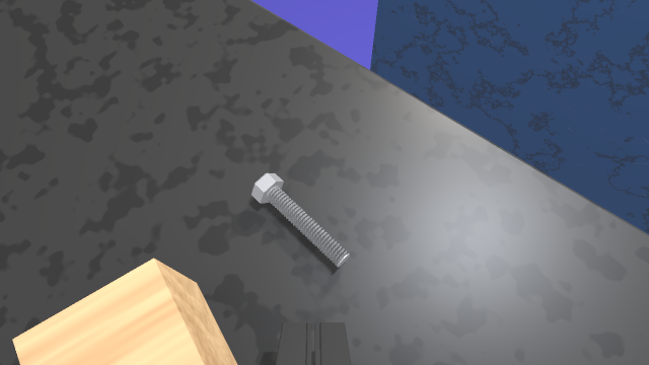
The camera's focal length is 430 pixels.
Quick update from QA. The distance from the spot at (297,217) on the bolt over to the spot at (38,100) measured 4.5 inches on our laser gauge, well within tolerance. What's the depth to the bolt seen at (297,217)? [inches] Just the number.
5.4
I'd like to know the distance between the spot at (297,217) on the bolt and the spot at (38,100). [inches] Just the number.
4.5
